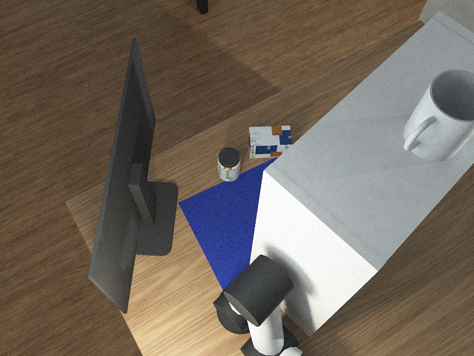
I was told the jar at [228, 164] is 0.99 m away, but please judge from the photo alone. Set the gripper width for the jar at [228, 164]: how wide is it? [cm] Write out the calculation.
Distance ≈ 136.7 cm
Edges: (217, 164), (240, 164)
Size in the image = 240 − 217 = 23 px
Focal length ≈ 490 px
Real size = distance × size in the image / focal length = 136.7 × 23 / 490 = 6.4 cm
